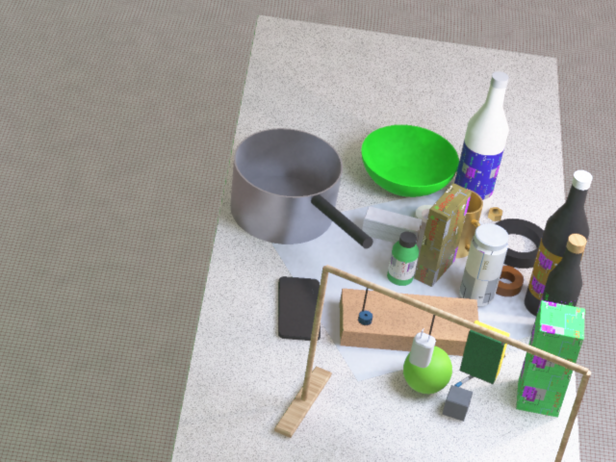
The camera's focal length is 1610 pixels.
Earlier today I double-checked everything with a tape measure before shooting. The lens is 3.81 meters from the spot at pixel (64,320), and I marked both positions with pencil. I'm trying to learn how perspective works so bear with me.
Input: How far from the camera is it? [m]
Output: Depth: 3.81 meters.
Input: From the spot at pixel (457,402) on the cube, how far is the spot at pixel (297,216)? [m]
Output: It comes to 0.48 meters.
